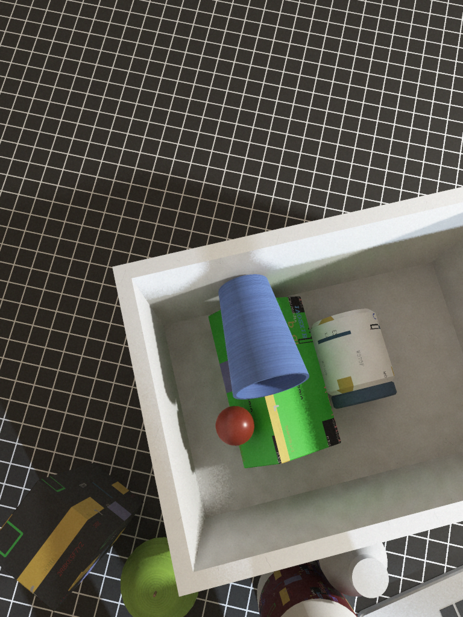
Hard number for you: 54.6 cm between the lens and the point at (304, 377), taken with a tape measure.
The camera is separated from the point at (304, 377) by 54.6 cm.
